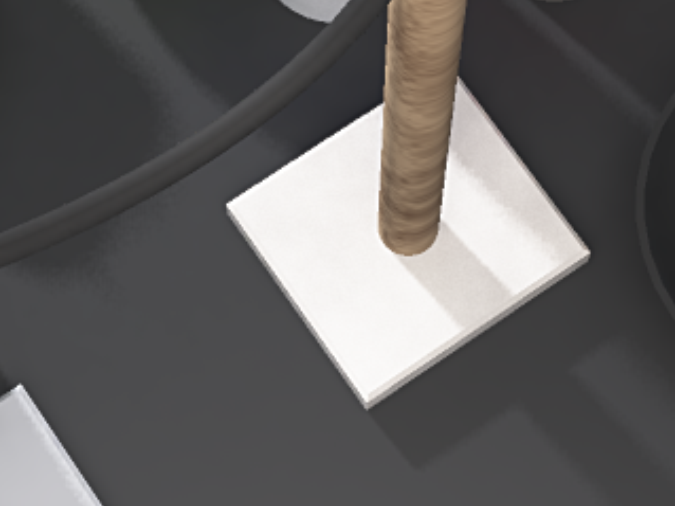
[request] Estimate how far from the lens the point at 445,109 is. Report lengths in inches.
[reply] approx. 32.3 inches
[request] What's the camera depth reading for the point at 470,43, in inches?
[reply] approx. 39.3 inches
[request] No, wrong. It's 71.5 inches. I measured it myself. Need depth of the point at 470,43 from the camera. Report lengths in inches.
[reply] 71.5 inches
